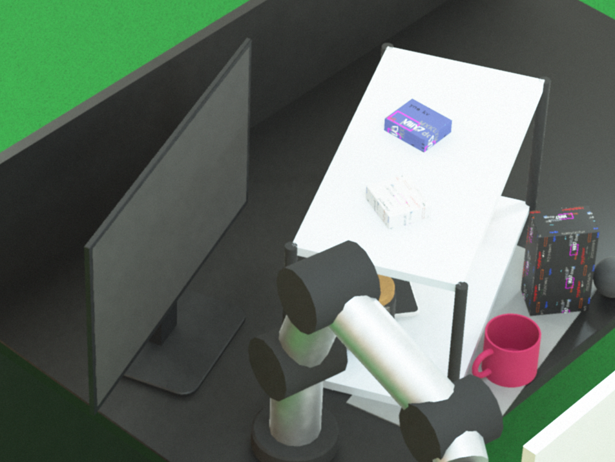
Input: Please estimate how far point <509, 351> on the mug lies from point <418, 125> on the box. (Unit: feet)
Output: 1.2 ft
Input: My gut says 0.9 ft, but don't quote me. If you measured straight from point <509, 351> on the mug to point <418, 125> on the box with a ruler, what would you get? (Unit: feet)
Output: 1.2 ft
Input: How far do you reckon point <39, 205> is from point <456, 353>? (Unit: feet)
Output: 2.4 ft
